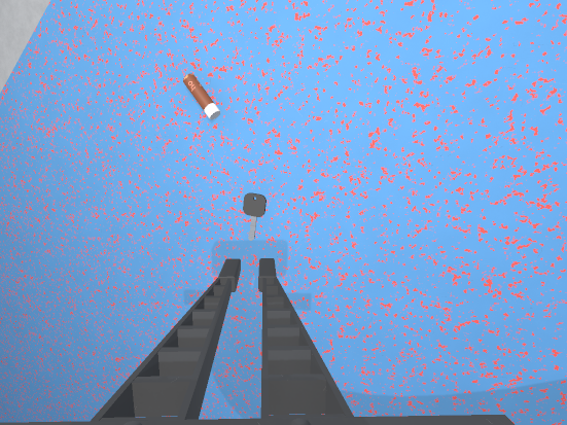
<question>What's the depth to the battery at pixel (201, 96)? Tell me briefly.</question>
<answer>9.1 inches, roughly.</answer>
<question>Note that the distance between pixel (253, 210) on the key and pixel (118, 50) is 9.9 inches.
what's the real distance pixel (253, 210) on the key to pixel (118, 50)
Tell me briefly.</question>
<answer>That's given as 9.9 inches.</answer>
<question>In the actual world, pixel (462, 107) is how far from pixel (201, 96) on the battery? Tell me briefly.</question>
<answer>I get 9.5 inches.</answer>
